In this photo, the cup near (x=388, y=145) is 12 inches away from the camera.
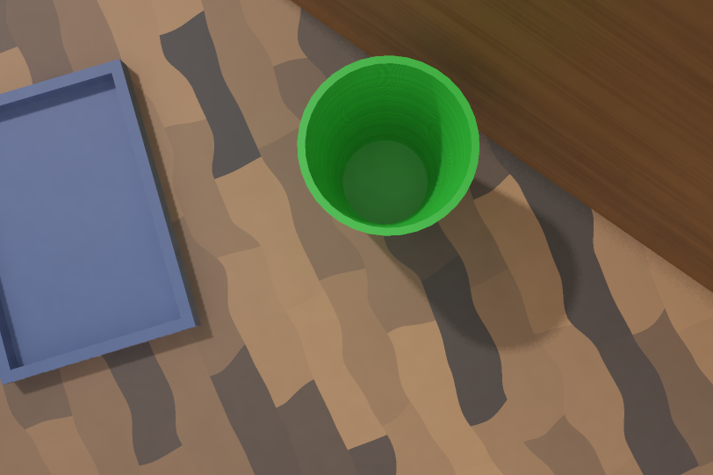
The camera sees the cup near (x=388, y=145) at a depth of 12 inches.
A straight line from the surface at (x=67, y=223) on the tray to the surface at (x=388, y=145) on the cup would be 5 inches long.
